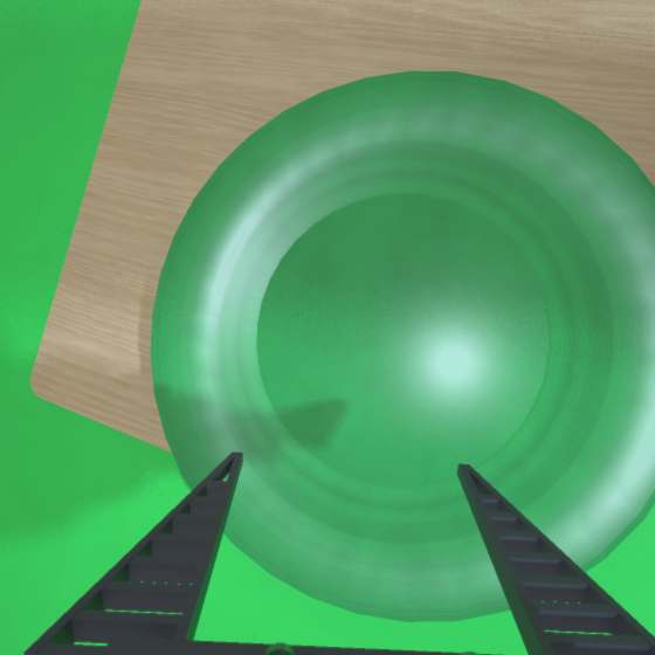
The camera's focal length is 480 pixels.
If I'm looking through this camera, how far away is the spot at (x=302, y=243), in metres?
0.257 m.
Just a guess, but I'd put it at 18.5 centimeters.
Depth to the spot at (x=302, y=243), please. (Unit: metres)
0.257 m.
